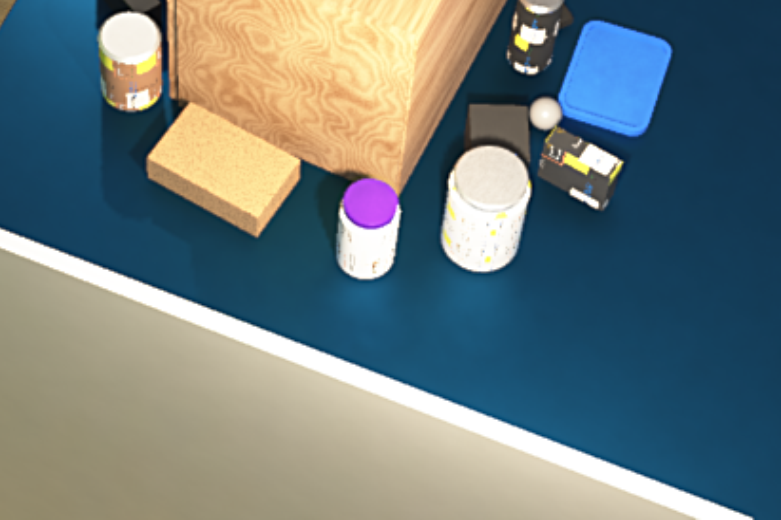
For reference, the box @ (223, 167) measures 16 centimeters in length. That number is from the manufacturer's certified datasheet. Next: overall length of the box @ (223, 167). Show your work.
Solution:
True span = 16.0 cm, as given
So the length is 16.0 cm.
